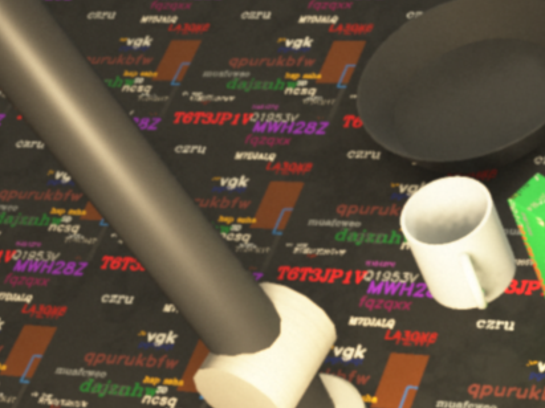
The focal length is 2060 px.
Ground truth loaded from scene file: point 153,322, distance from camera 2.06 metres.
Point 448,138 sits 2.09 metres from the camera.
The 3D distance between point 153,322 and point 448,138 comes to 0.35 metres.
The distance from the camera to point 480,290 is 1.86 metres.
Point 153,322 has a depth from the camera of 2.06 metres.
